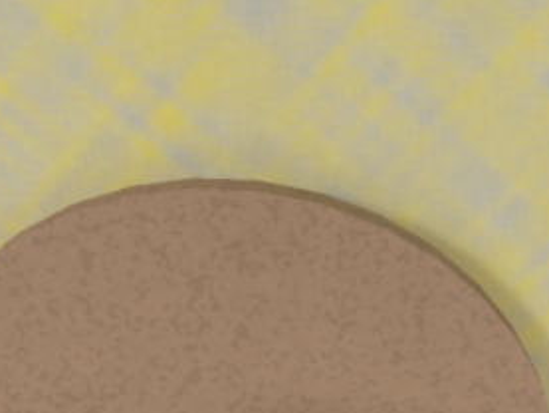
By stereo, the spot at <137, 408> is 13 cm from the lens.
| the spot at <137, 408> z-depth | 13 cm. |
